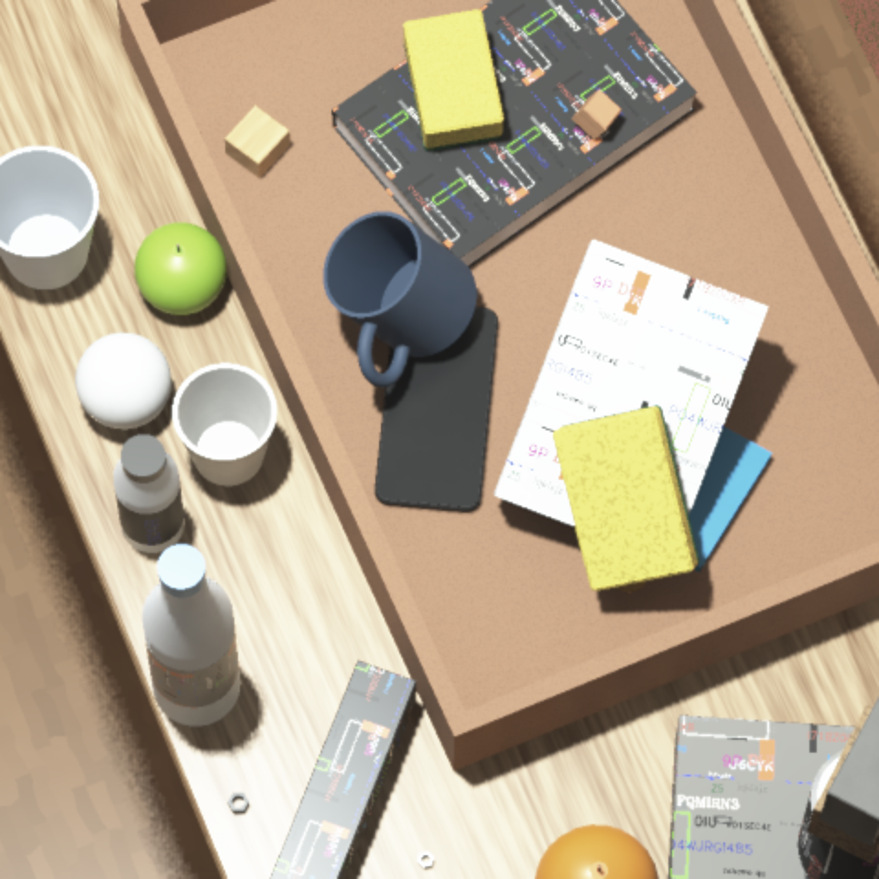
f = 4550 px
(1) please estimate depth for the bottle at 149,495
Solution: 3.05 m.
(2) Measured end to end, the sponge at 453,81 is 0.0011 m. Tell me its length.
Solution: It looks closer to 0.09 m, so I'd double-check that 0.0011 m.
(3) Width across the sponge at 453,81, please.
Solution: 0.06 m.
